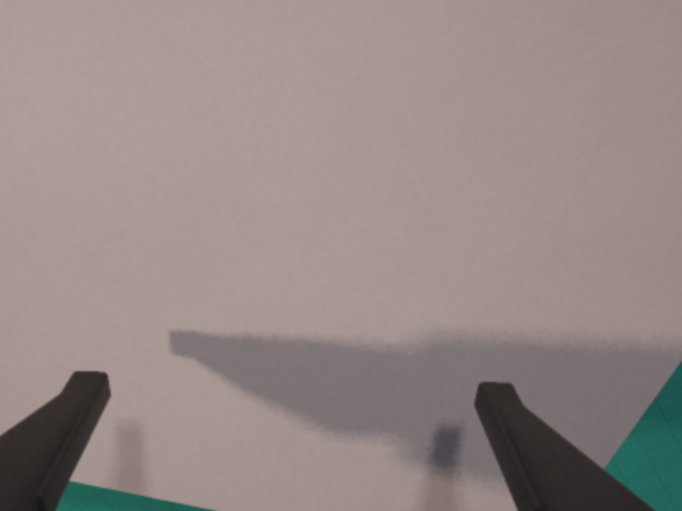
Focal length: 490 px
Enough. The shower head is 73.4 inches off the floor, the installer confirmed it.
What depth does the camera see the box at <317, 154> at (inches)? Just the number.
4.1
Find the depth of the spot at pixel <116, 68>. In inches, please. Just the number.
3.7
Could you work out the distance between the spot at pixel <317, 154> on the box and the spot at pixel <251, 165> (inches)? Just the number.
0.6
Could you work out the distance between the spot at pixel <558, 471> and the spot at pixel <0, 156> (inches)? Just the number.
4.9
